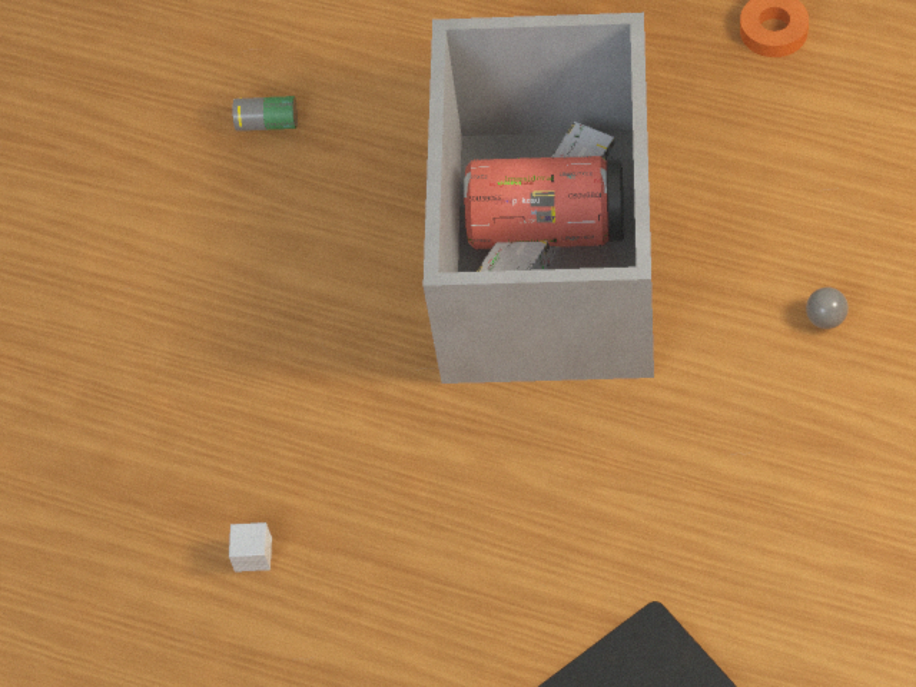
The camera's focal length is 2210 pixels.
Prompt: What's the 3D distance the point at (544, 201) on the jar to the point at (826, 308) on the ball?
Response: 0.28 m

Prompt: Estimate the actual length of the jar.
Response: 0.15 m

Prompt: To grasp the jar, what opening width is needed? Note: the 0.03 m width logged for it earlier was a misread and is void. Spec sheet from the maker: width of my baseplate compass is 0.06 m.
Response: 0.08 m

